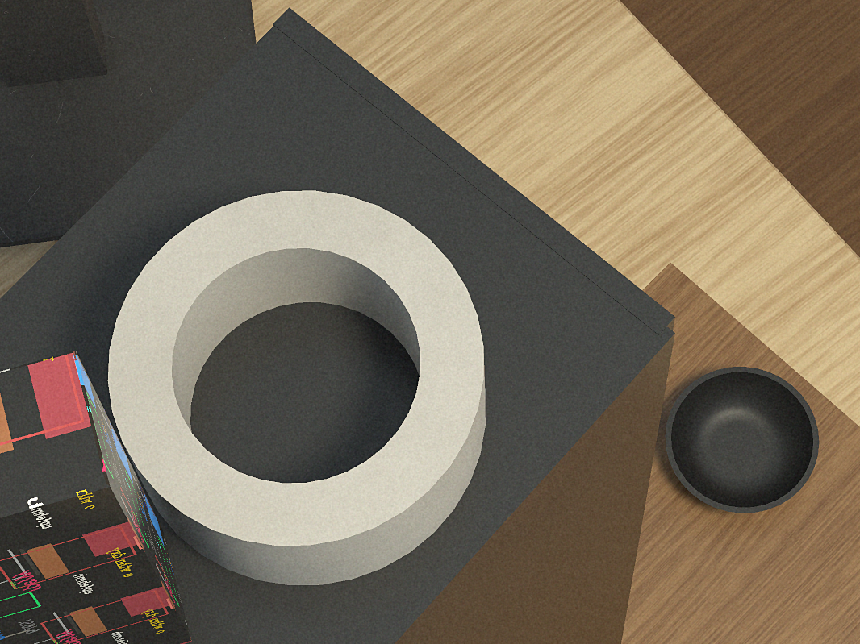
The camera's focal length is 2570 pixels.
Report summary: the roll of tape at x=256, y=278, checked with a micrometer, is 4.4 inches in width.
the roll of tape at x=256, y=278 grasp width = 4.4 inches
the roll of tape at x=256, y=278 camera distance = 31.4 inches
